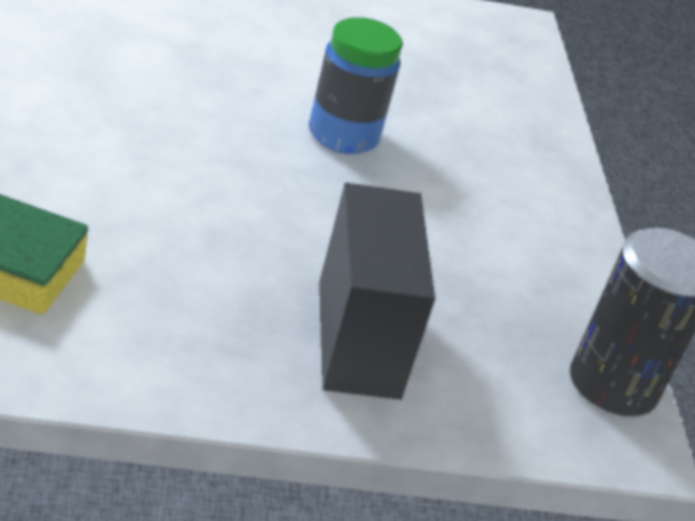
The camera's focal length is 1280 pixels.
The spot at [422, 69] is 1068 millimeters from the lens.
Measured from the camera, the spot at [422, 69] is 1068 millimeters away.
